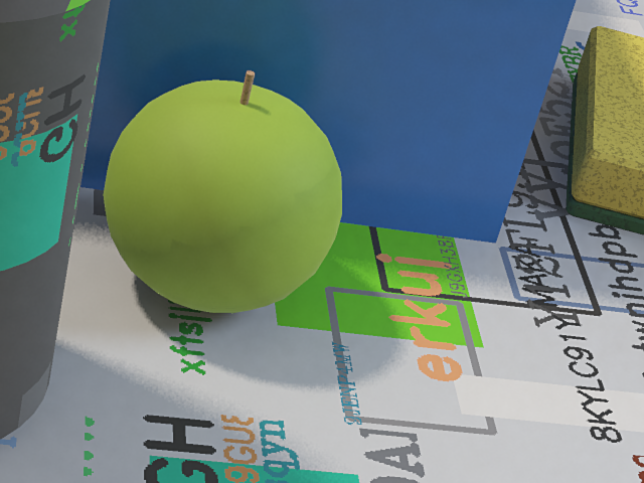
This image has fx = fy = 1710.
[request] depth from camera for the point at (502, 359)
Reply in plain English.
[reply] It's roughly 53.6 cm from the lens.
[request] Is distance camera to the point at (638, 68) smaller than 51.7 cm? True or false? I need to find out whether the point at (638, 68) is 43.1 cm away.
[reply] false
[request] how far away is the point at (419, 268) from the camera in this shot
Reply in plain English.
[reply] Looks like 56.8 cm.
